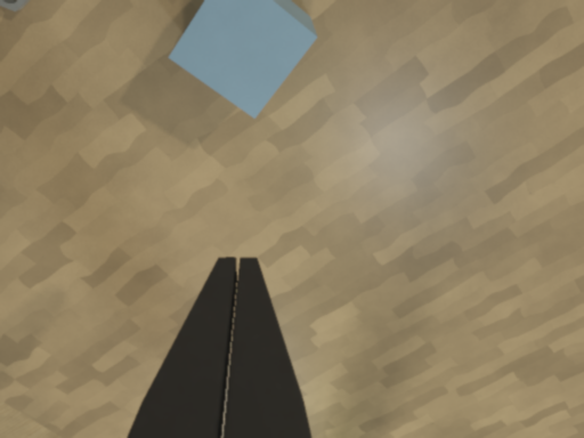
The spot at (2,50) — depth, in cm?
28.5 centimeters
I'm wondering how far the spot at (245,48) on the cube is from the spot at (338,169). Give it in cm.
11.4 centimeters
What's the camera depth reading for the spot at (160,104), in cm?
30.4 centimeters
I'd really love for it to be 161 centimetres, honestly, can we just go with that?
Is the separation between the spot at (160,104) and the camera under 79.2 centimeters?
Yep
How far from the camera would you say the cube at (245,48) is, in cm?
24 centimeters
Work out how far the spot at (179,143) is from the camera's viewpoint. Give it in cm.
31.7 centimeters
